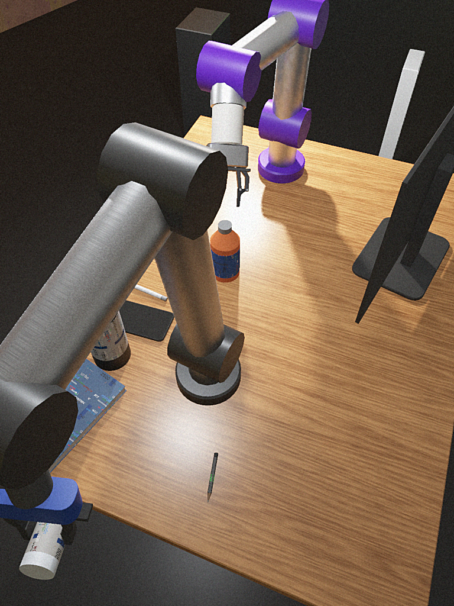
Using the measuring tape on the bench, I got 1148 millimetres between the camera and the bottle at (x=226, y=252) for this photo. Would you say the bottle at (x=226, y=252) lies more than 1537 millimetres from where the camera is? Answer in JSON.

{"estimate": false}

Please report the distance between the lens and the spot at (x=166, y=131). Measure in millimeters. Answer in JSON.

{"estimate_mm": 3243}

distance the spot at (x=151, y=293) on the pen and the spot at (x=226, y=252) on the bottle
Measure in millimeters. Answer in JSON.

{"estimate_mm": 207}

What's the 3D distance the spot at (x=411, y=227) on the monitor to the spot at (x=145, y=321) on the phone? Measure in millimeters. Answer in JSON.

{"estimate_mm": 624}

